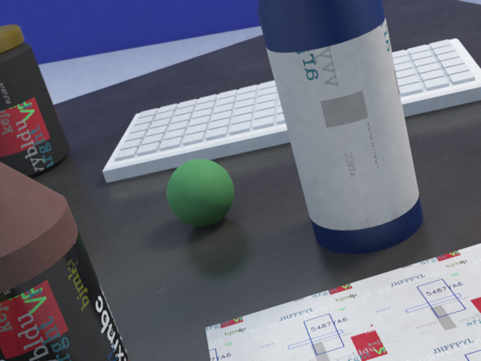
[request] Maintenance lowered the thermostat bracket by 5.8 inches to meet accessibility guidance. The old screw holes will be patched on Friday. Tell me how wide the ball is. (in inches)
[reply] 1.6 inches, roughly.
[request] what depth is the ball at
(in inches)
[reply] 18.1 inches or so.
